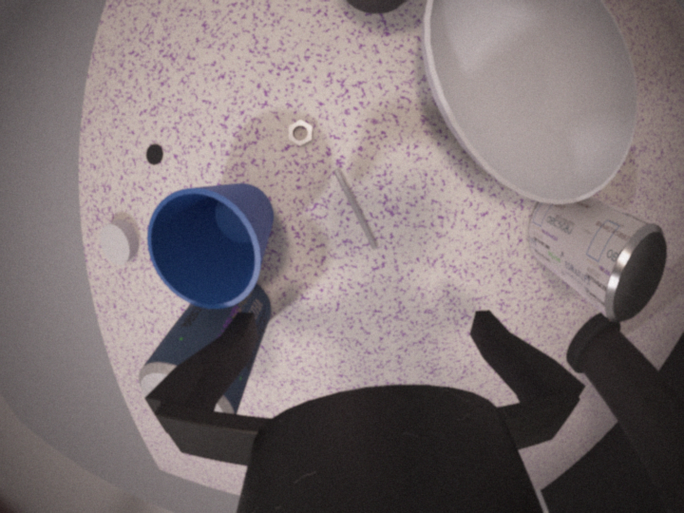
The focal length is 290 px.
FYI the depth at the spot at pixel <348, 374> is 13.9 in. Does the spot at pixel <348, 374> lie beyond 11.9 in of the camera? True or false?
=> True.
